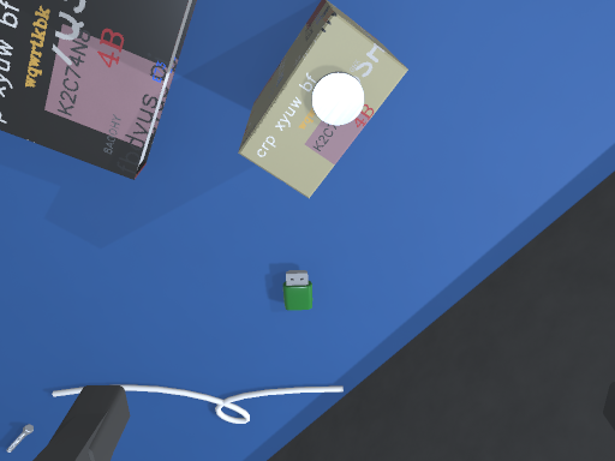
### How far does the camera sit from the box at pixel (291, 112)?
Approximately 20.2 centimeters.

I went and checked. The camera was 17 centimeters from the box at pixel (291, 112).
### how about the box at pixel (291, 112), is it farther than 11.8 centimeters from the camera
Yes.

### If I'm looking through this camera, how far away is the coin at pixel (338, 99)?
16.7 centimeters.

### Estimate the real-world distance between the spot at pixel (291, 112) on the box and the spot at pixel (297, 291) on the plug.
It comes to 13.2 centimeters.

